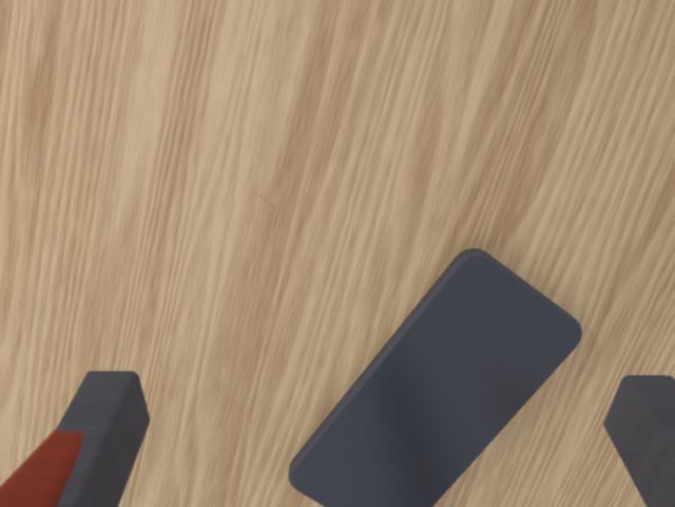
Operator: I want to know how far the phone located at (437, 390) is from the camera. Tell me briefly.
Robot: Around 23.8 centimeters.
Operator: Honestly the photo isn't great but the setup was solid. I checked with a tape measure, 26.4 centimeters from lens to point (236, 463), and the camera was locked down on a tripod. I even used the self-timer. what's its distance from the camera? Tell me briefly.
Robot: It's 26.4 centimeters away.
